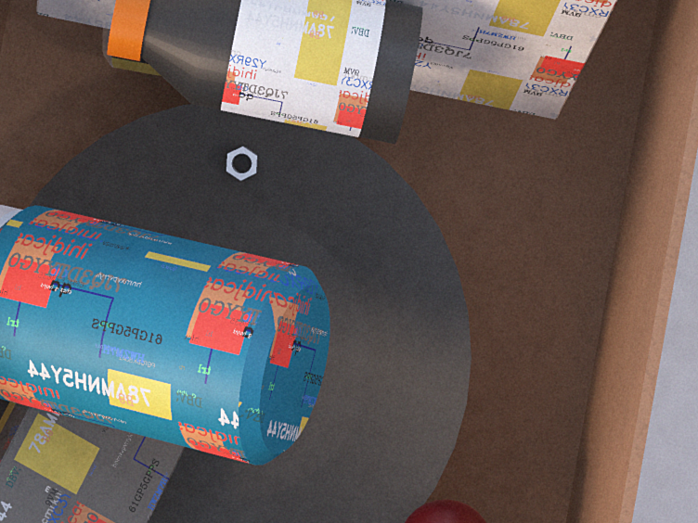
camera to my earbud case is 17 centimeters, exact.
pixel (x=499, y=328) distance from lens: 116.6 centimeters.
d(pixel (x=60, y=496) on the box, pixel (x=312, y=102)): 19.9 centimeters.
